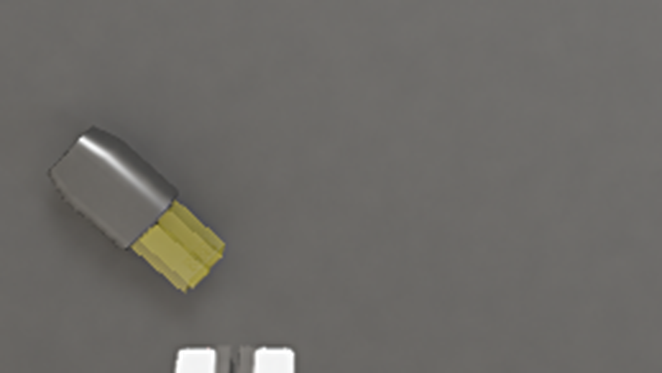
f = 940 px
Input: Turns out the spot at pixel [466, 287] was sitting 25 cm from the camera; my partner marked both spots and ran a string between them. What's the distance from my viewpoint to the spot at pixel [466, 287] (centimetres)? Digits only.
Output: 25
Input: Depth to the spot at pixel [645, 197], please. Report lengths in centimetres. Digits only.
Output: 24
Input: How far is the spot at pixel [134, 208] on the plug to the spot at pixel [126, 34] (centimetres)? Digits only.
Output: 4
